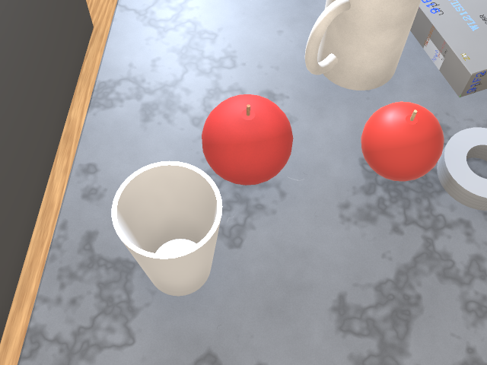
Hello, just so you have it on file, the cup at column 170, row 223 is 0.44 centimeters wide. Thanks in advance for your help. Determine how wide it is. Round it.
0.44 centimeters can't be right. It looks like about 6 centimeters.

